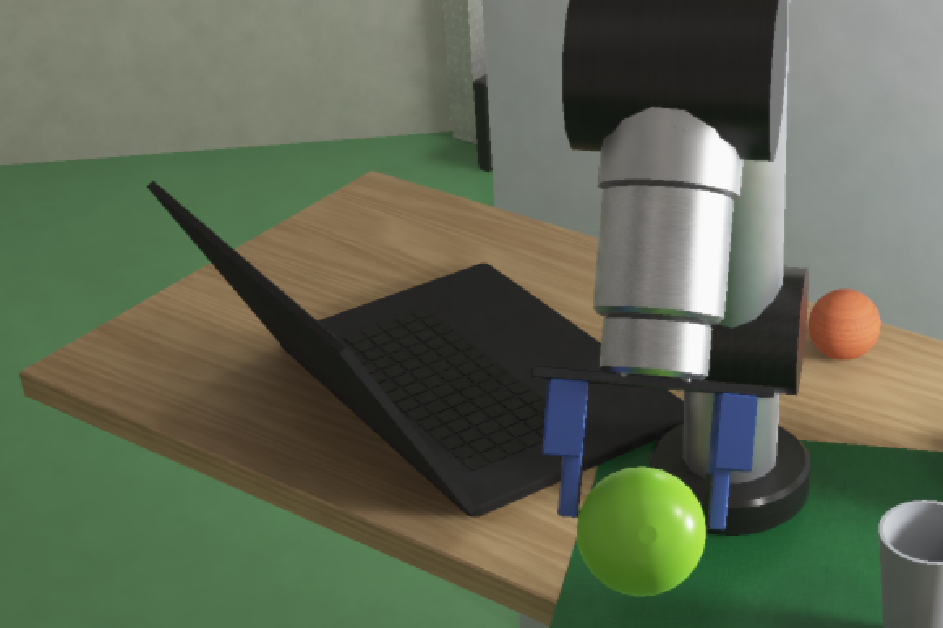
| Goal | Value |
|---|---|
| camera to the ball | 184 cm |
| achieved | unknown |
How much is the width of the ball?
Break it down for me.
Depth ≈ 159.0 cm
Edge pixels: (819, 349), (869, 300)
Size in pixels = sqrt((869 - 819)^2 + (349 - 300)^2) = 70 px
Focal length ≈ 1730 px
Physical size = depth * size in pixels / focal length = 159.0 * 70 / 1730 = 6.4 cm
